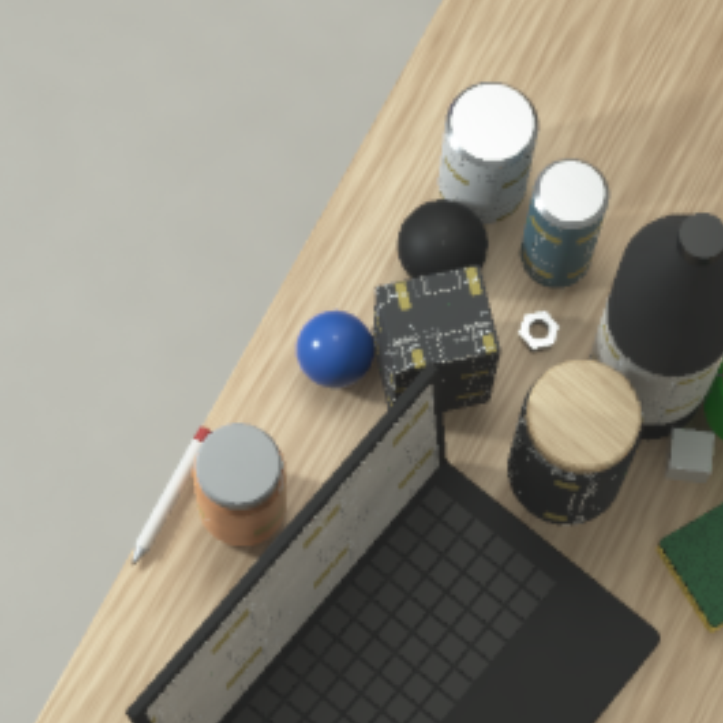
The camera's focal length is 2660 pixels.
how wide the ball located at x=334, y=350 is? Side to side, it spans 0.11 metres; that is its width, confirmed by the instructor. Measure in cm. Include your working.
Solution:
Real span = 11.0 cm (as stated)
There's nothing to calculate: the width is 11.0 cm.
